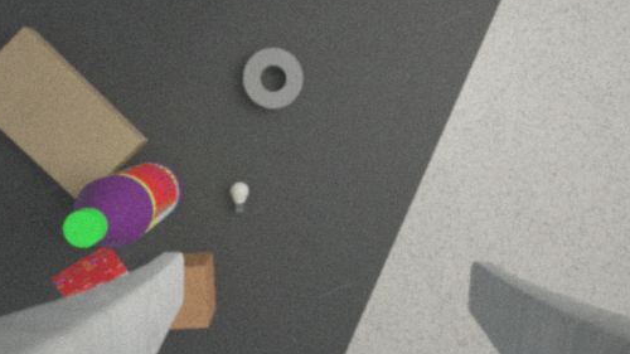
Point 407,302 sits 1305 mm from the camera.
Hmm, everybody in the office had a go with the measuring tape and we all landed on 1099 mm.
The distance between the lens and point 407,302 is 1099 mm.
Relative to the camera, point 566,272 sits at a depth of 1109 mm.
